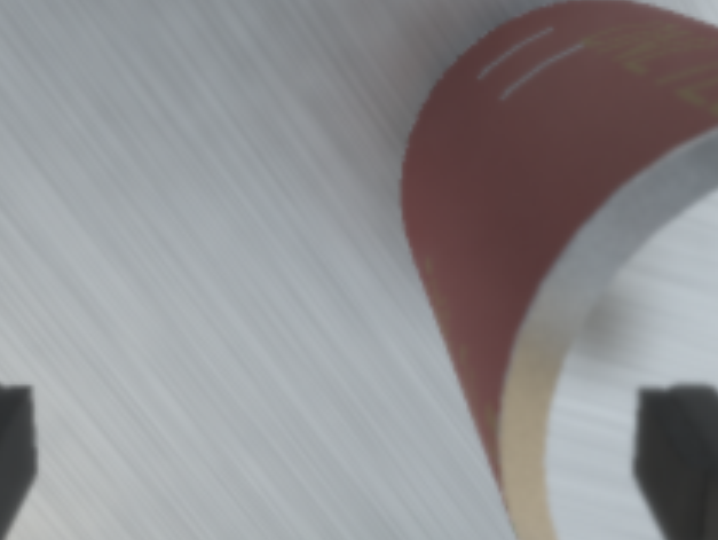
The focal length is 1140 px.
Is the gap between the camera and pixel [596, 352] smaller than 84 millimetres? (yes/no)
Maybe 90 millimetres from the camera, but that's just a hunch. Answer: No
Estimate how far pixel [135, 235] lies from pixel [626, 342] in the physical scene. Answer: About 129 millimetres
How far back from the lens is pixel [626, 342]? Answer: About 121 millimetres
